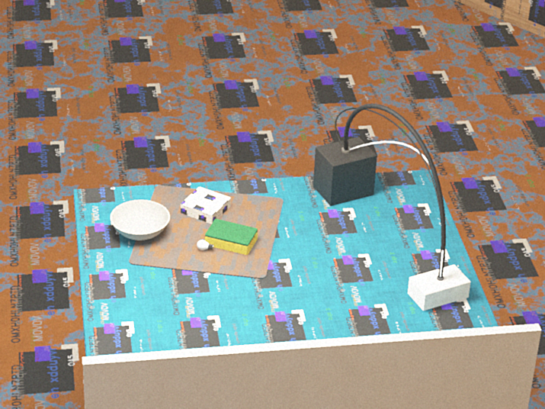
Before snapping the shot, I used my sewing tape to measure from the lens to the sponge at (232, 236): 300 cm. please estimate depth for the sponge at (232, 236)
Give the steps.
Depth = 300.0 cm, as given
So the depth is 300.0 cm.
